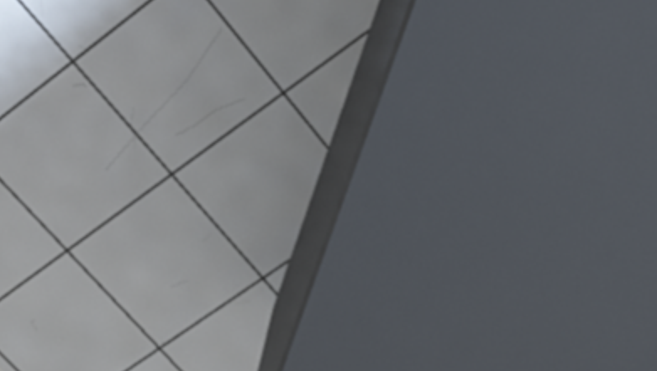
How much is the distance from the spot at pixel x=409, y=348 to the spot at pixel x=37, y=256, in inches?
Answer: 5.5 inches
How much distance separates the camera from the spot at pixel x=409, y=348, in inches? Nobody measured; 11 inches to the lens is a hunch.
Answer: 7.8 inches
